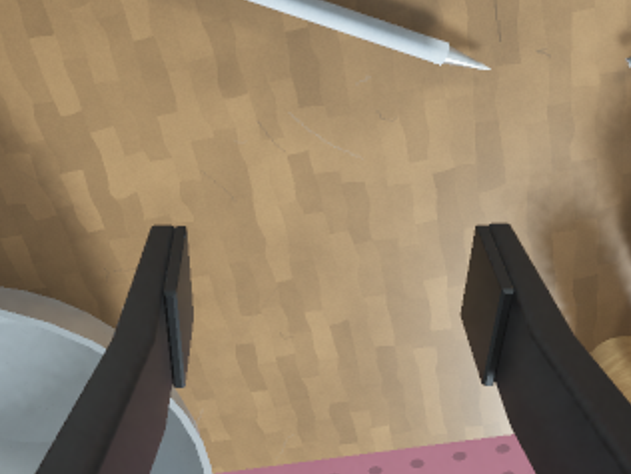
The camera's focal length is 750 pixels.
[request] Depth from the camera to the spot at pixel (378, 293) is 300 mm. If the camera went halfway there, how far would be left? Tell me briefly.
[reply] That comes to 150 mm.
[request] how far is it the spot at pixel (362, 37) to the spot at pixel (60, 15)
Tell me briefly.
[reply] 95 mm
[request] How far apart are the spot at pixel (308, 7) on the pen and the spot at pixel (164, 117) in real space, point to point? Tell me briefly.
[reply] 64 mm
